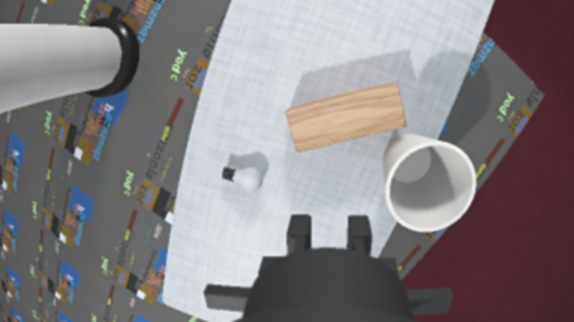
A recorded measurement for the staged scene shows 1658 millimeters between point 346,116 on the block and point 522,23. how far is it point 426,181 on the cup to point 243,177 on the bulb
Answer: 246 millimeters.
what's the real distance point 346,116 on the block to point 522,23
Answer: 1658 millimeters.
